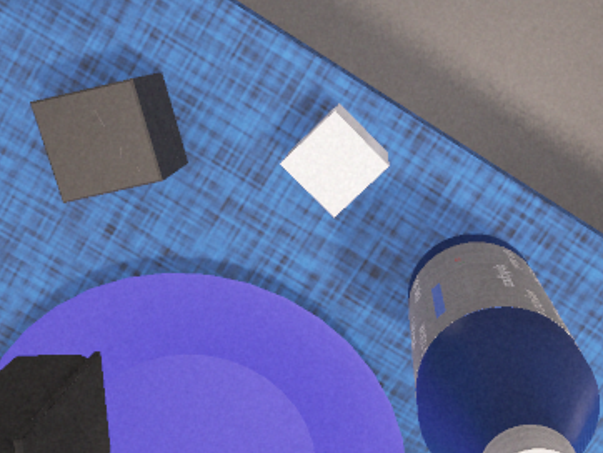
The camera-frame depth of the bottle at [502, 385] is 23.4 cm.
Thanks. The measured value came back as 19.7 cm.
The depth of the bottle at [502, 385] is 19.7 cm.
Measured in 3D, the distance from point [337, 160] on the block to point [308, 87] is 3.9 cm.
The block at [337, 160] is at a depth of 27.1 cm.
